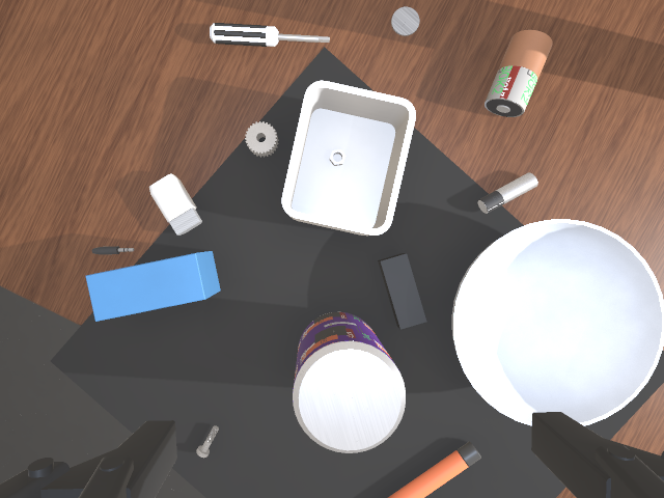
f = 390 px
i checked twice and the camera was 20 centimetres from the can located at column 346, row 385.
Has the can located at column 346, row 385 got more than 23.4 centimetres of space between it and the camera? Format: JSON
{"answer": false}
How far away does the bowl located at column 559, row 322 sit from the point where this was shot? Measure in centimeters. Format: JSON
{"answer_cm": 29.2}
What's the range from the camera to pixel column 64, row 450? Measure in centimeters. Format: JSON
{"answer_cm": 95.5}
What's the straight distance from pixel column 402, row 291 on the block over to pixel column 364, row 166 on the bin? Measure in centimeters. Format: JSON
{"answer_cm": 9.2}
